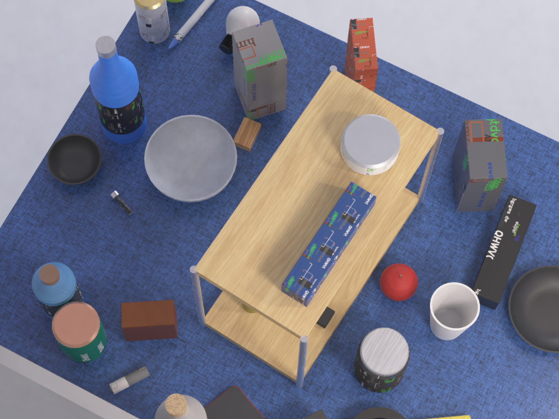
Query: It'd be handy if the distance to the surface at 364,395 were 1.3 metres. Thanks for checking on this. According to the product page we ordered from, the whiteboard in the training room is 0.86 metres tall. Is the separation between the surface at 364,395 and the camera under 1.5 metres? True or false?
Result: false
